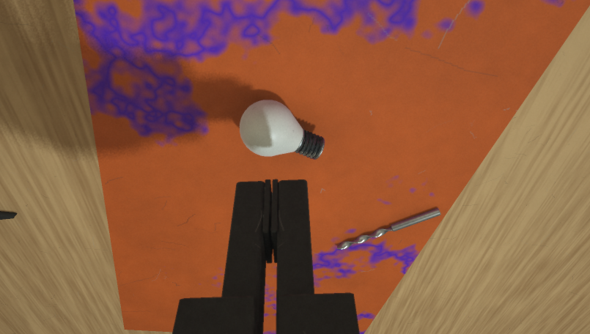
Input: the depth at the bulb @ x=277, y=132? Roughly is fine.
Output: 20 cm
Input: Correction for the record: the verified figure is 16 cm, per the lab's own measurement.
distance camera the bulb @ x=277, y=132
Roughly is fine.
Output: 16 cm
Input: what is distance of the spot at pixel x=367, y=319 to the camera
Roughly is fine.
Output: 31 cm
